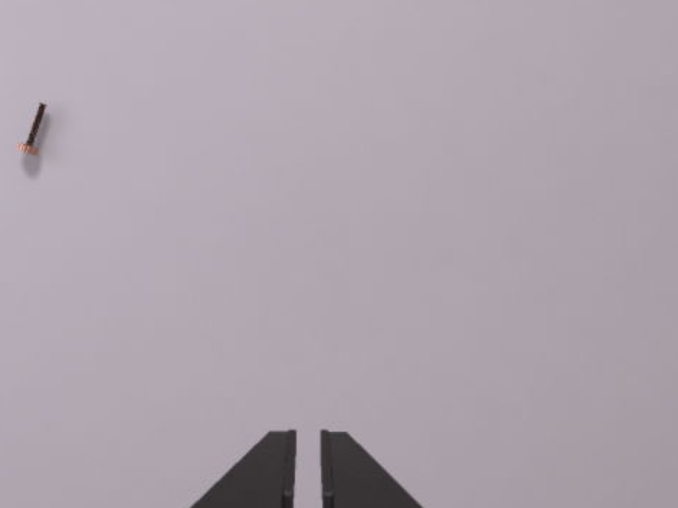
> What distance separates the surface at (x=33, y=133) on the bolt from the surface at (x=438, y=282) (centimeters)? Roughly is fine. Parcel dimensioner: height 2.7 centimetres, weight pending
Just about 16 centimetres.
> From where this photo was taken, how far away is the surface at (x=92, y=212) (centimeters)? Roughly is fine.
Looks like 22 centimetres.
